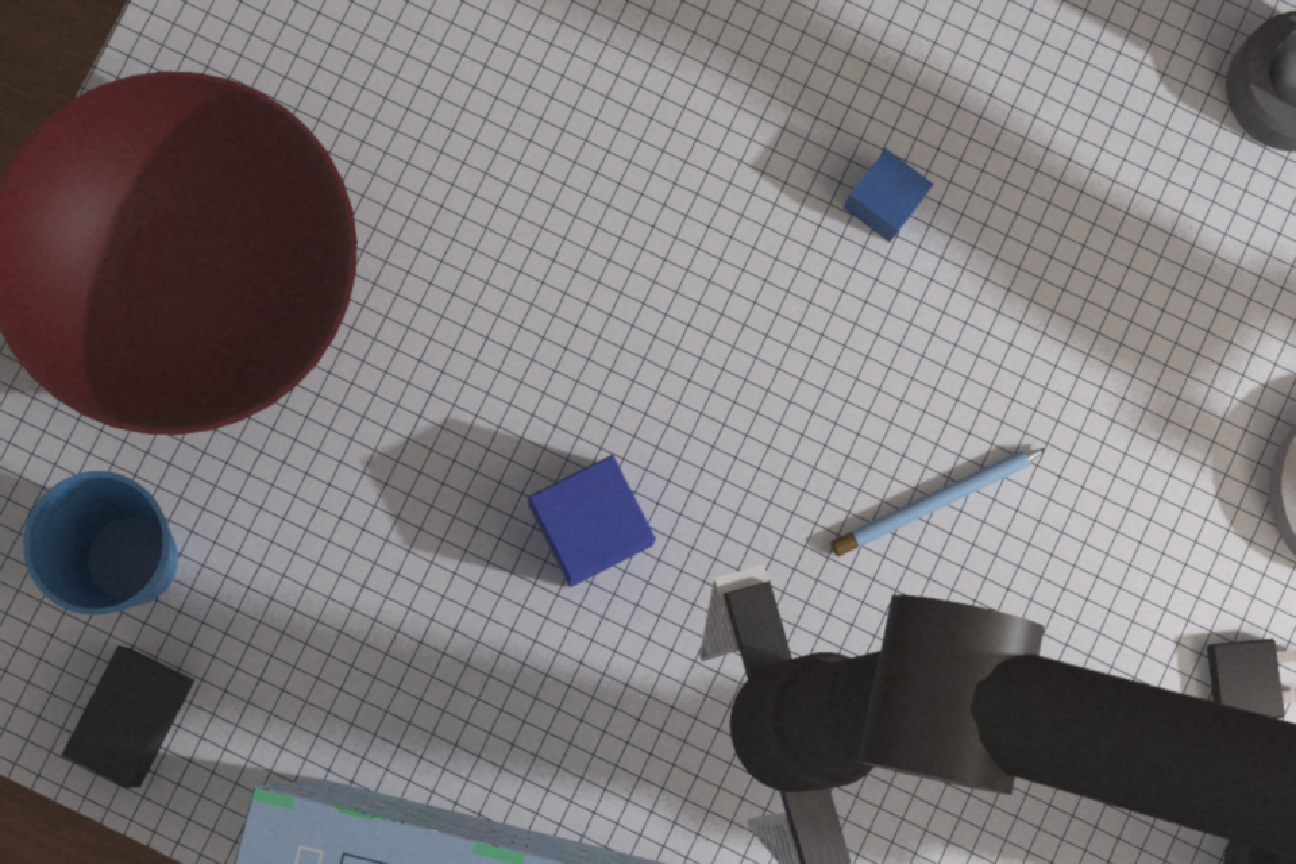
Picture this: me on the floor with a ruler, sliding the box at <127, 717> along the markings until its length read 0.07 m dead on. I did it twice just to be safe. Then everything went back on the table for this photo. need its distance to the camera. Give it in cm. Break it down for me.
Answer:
Real span = 7.0 cm (as stated)
Edge pixels: (99, 774), (156, 660)
Apparent span = √((156 − 99)² + (774 − 660)²) = 127 px
Focal length ≈ 2450 px
Distance from the camera = focal length × real span / apparent span = 2450 × 7.0 / 127 = 135.0 cm
